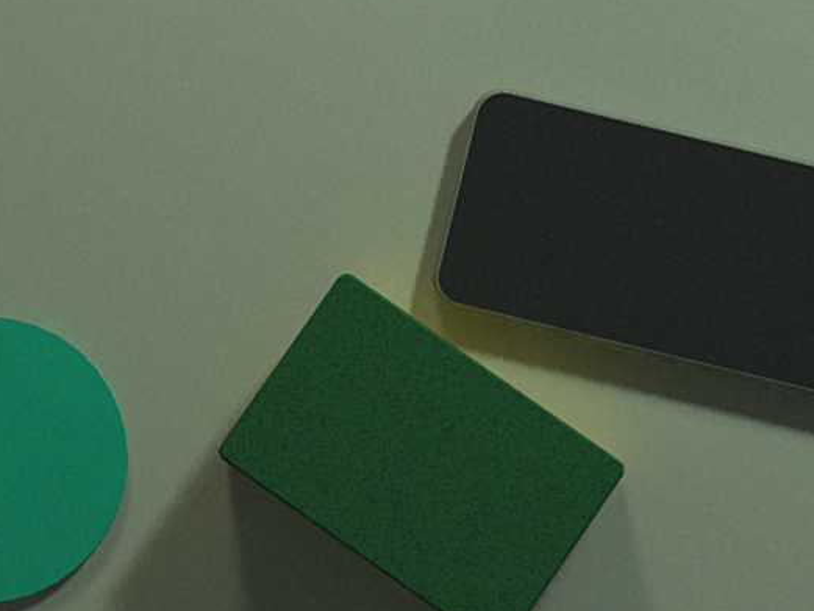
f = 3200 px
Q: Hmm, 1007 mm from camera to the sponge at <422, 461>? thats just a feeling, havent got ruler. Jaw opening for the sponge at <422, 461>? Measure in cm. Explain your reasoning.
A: Depth ≈ 97.9 cm
Endpoints: (357, 553), (486, 369)
Size in pixels = √((486 − 357)² + (553 − 369)²) = 225 px
Actual size = depth × size in pixels / focal length = 97.9 × 225 / 3200 = 6.9 cm
